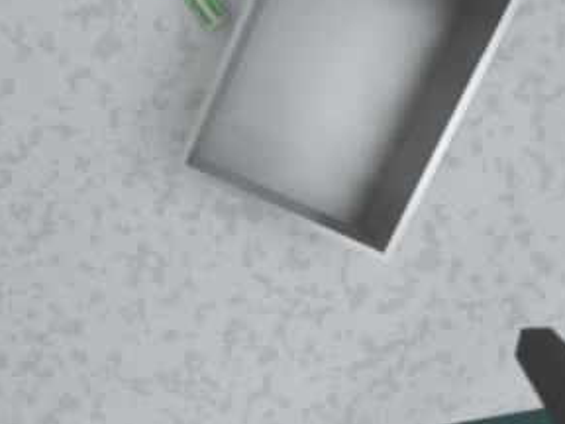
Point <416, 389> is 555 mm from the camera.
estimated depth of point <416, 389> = 555 mm
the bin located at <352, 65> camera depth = 512 mm
